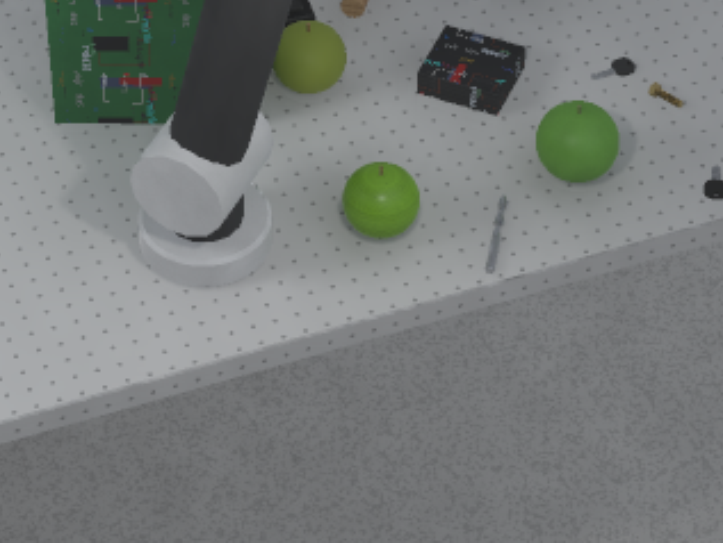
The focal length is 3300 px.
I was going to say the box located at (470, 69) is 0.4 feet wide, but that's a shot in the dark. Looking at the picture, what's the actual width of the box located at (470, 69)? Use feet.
0.3
